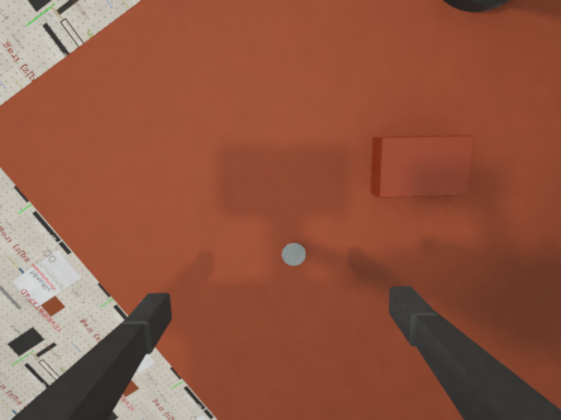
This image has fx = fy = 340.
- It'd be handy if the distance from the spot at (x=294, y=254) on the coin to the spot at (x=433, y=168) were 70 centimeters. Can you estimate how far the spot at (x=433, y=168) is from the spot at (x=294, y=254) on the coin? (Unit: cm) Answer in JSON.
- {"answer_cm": 13.5}
